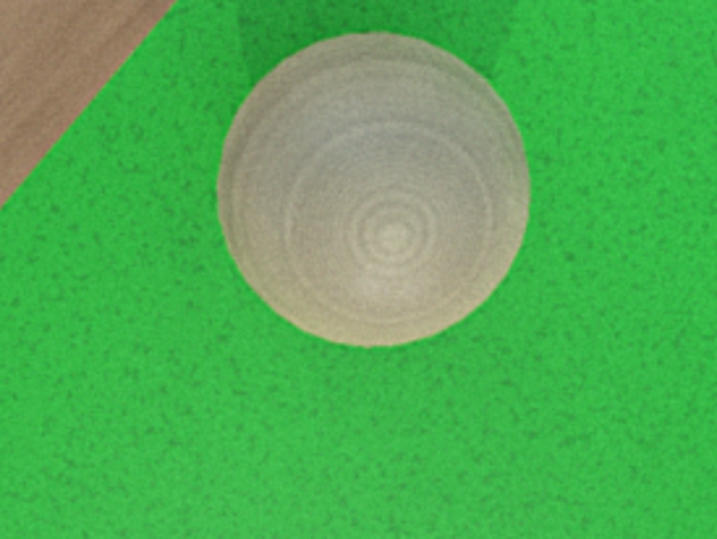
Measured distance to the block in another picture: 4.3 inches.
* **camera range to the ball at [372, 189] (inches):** 7
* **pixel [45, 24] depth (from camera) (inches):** 9
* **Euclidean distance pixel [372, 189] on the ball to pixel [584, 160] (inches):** 4
